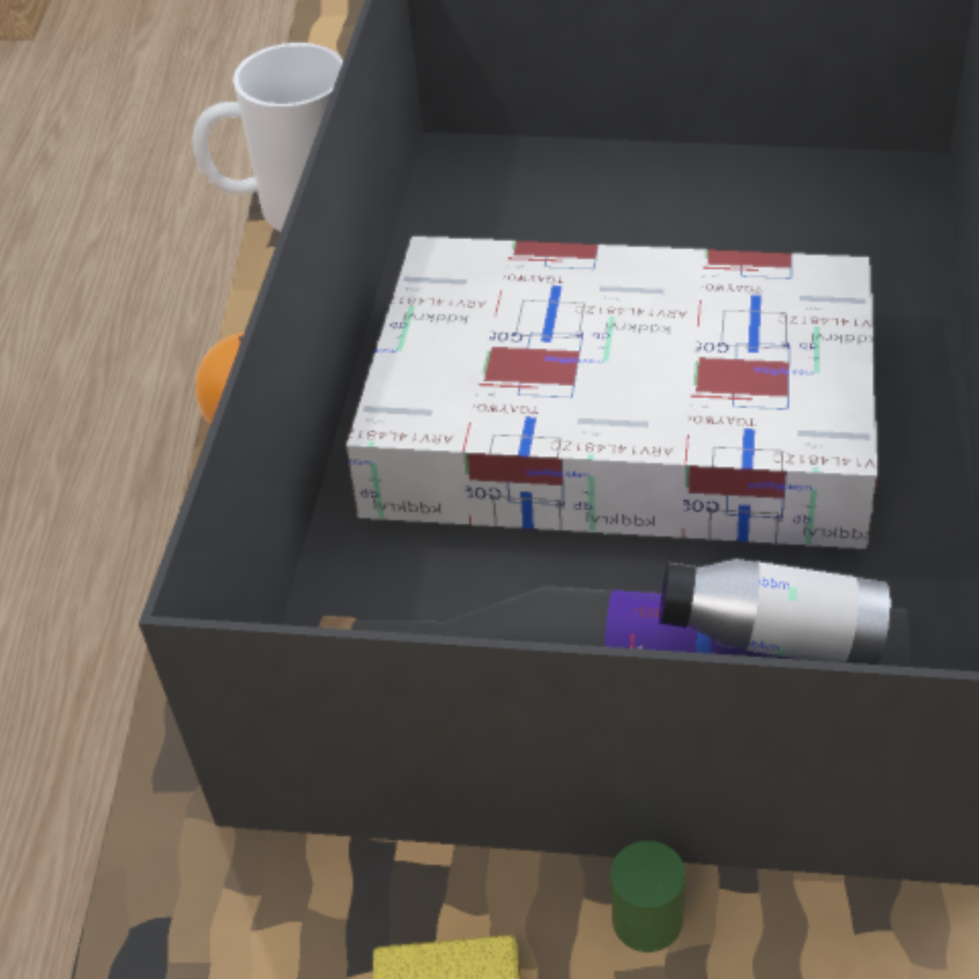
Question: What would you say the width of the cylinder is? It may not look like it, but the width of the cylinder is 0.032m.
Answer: 0.032m

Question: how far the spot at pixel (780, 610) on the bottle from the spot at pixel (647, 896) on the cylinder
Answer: 0.146m

